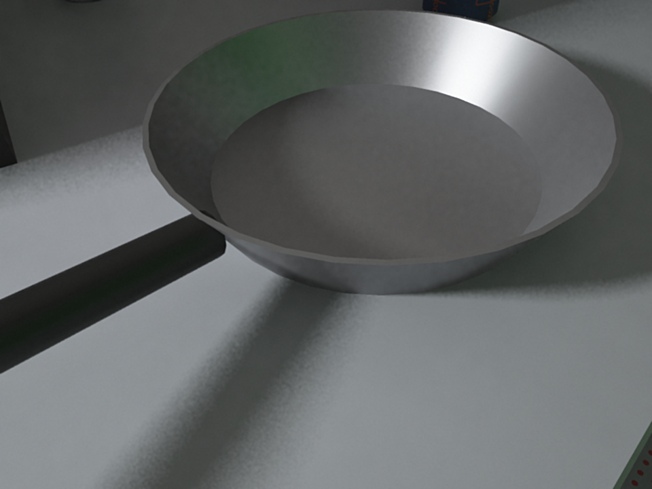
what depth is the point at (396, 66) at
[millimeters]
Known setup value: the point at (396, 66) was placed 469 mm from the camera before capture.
469 mm from the camera.
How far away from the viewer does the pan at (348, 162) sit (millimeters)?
The depth is 395 mm.
